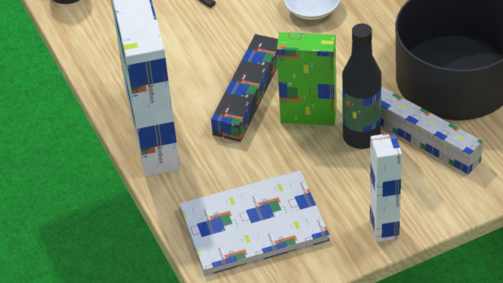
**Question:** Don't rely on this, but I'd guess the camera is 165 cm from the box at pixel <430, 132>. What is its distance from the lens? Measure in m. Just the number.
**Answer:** 2.22

